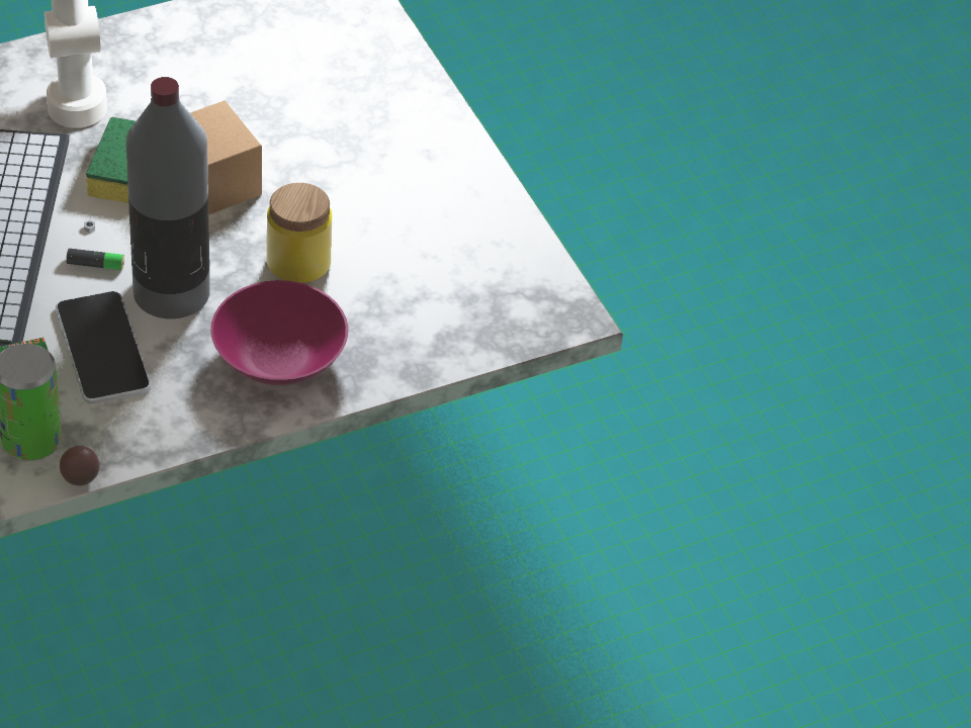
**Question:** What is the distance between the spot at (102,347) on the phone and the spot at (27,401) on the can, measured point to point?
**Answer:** 0.2 m

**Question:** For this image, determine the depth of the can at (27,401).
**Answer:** 2.88 m

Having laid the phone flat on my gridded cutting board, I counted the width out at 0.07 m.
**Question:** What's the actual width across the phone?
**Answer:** 0.07 m

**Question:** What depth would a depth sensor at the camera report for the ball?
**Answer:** 2.66 m

